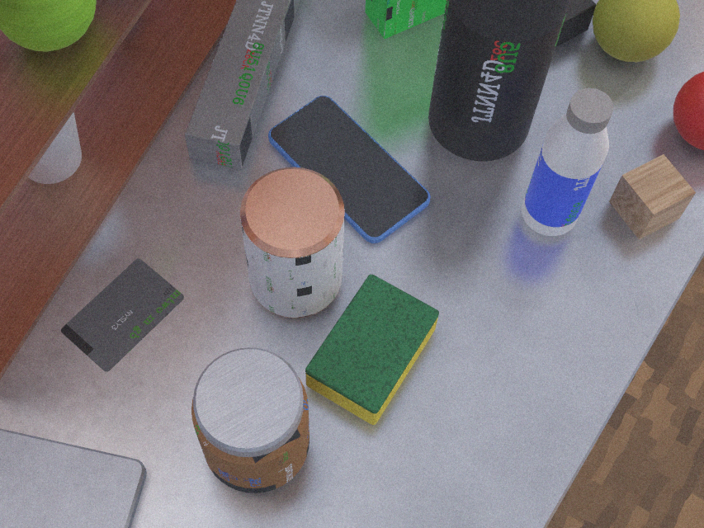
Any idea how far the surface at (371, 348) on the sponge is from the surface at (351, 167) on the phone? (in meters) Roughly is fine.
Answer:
0.18
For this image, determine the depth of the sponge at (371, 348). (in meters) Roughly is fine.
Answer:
0.75
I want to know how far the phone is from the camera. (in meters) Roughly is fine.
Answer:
0.85
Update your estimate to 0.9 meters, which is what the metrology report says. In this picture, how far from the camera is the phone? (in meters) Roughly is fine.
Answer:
0.9
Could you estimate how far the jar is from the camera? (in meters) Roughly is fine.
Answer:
0.7
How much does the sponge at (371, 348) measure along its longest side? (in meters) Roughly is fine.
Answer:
0.1
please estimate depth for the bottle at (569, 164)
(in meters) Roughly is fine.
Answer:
0.78
